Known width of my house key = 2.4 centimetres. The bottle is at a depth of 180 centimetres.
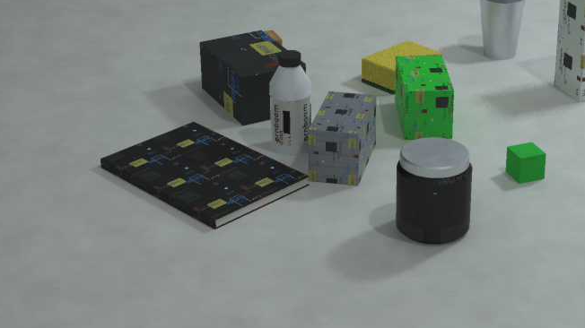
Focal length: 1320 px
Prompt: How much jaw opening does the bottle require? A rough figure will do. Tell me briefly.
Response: The span of the bottle from edge to edge is 6 centimetres.

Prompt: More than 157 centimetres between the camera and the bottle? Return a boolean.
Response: True

